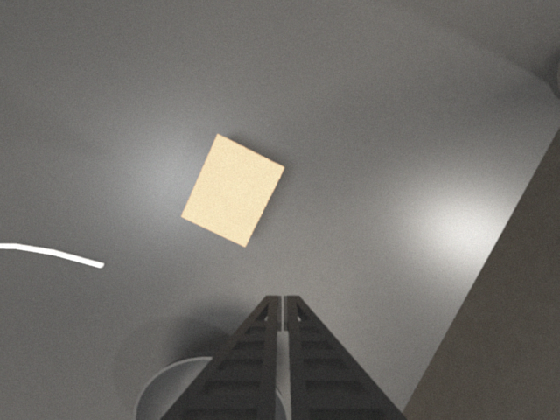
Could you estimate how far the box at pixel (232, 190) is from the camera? About 25 cm.
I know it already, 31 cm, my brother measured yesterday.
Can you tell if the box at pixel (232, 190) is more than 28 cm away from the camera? Yep.
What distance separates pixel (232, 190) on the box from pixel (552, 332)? About 66 cm.
